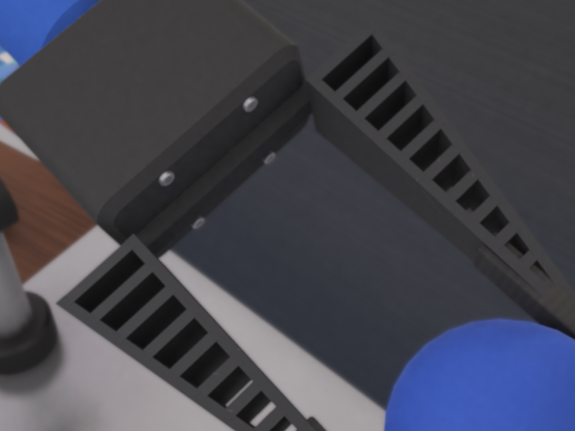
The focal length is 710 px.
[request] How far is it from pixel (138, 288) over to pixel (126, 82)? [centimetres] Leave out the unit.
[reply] 6.3
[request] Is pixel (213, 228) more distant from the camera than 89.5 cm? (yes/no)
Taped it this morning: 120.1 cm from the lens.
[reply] Yes
